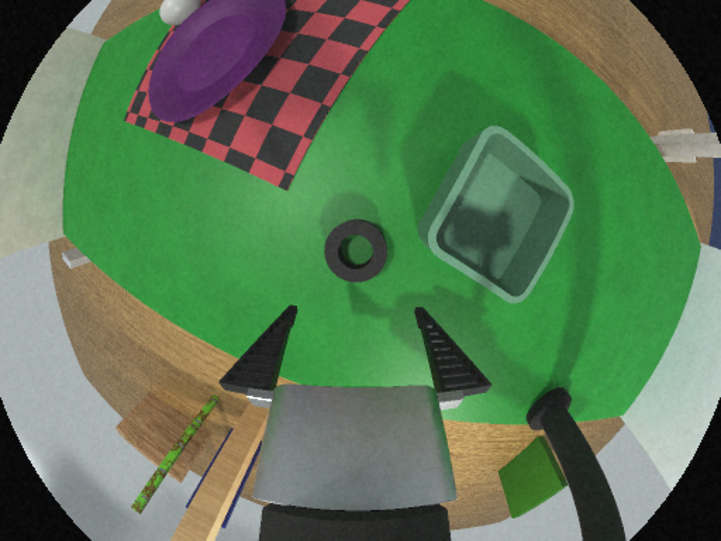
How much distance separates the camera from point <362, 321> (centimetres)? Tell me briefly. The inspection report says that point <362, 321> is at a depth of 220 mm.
22 centimeters, going by the figure you gave.

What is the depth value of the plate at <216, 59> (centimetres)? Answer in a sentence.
The depth is 14.9 centimeters.

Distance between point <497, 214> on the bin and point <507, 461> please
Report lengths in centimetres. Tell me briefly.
206 centimeters

